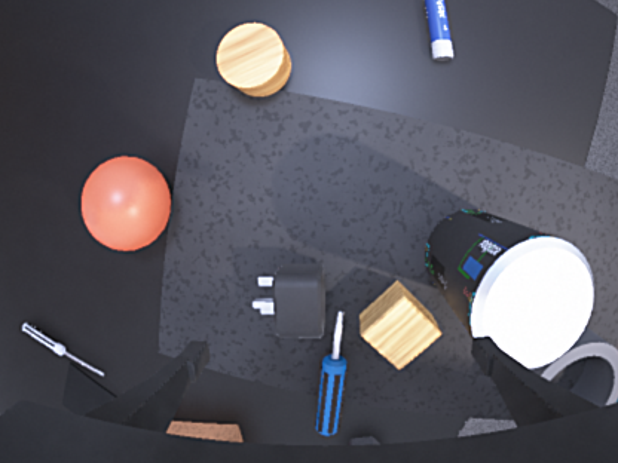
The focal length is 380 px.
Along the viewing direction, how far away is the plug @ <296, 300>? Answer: 242 mm from the camera.
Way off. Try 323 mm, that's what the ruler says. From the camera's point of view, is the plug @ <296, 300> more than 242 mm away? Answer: Yes
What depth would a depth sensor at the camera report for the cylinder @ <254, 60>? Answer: 302 mm.
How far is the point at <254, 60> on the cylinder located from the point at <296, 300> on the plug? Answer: 209 mm
